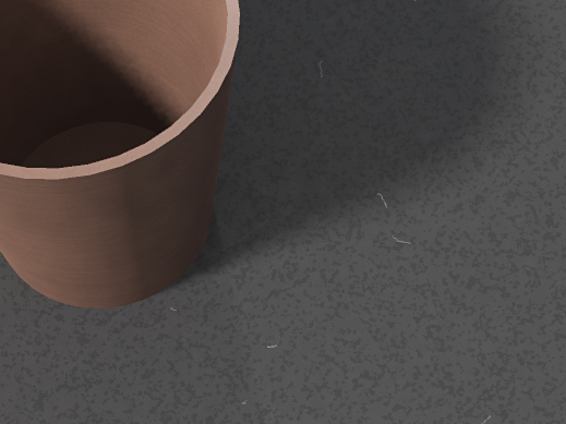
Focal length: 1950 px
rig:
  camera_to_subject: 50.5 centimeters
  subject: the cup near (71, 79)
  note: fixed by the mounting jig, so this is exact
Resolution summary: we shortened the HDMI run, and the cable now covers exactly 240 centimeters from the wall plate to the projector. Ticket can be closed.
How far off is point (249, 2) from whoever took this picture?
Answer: 54.2 centimeters
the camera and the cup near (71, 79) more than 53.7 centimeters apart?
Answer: no
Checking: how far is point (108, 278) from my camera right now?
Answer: 47.8 centimeters
